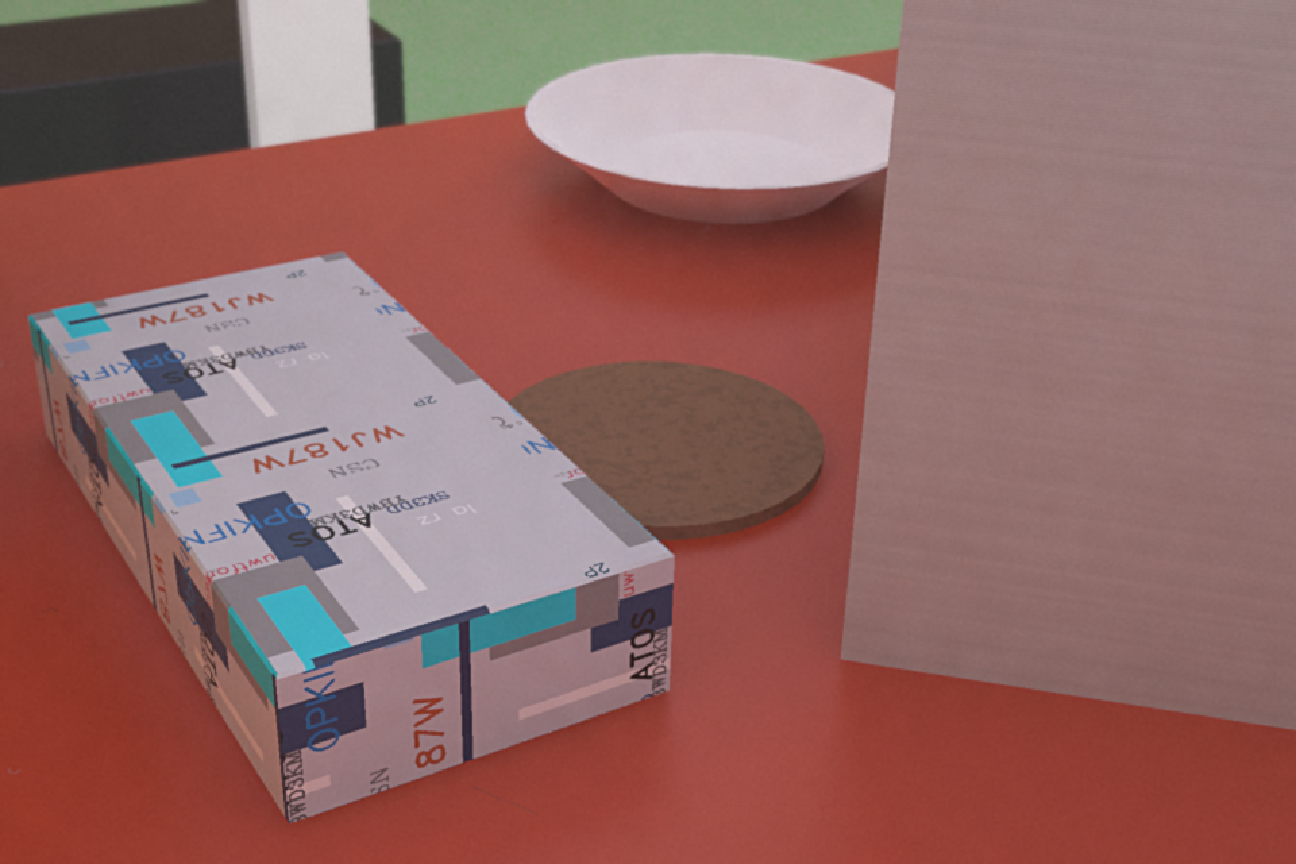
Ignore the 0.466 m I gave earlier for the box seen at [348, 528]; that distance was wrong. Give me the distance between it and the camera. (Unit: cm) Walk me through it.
Physical span ≈ 9.5 cm
Edge pixels: (163, 618), (507, 403)
Apparent span = √((507 - 163)² + (618 - 403)²) = 406 px
Focal length ≈ 1810 px
Distance = focal length · physical span / apparent span = 1810 · 9.5 / 406 = 42.4 cm
